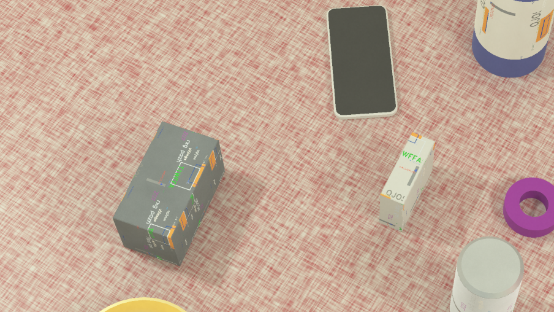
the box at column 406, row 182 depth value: 1.3 meters
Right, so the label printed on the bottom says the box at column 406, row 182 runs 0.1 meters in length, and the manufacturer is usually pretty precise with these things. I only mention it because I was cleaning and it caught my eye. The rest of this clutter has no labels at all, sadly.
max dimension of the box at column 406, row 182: 0.1 meters
